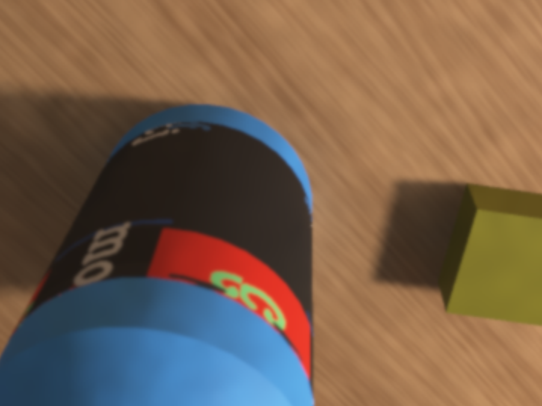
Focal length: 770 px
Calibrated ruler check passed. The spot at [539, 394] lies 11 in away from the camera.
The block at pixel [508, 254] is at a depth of 9.1 in.
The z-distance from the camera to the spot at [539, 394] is 11 in.
